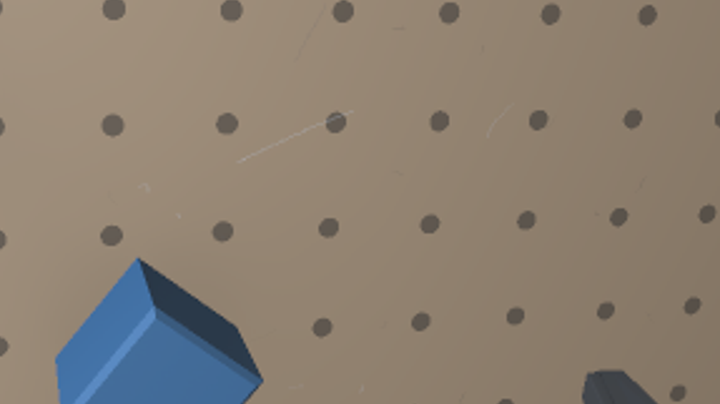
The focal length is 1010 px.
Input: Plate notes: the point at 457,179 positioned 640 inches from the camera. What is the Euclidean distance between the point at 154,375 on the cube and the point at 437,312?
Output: ~2.9 inches
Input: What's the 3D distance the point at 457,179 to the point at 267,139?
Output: ~1.7 inches
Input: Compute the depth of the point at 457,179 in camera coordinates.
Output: I think there's been a mix-up: it looks like 8.8 inches, not 640 inches.
